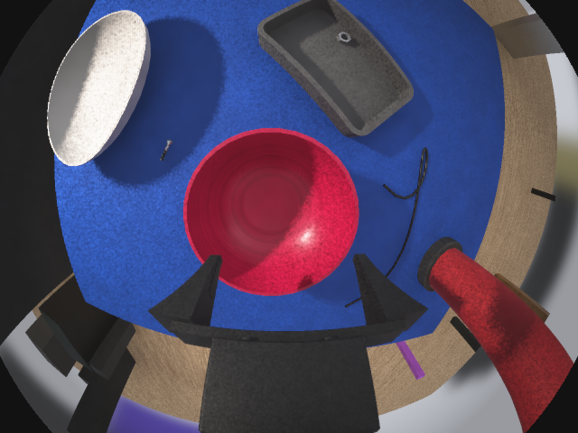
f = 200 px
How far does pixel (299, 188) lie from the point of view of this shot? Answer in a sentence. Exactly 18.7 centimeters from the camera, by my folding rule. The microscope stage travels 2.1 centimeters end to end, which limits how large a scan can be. It's 18.7 centimeters away.
